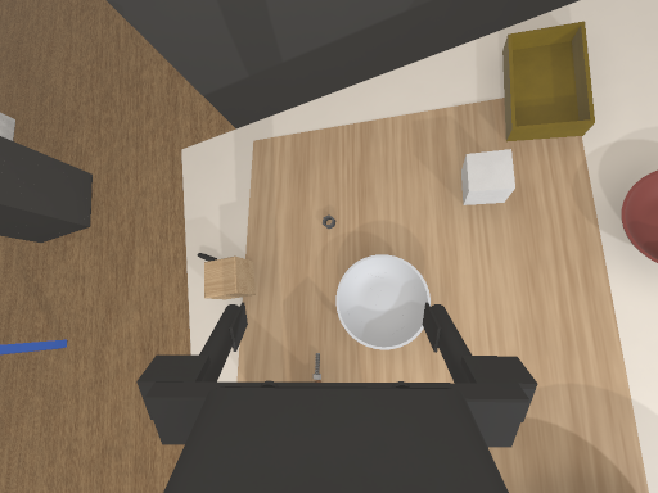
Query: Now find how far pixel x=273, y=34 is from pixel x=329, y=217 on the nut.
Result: about 39.2 centimetres
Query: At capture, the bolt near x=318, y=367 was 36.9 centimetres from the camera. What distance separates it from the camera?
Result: 36.9 centimetres
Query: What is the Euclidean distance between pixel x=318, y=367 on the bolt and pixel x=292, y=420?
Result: about 32.4 centimetres
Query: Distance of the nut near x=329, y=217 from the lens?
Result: about 40.4 centimetres
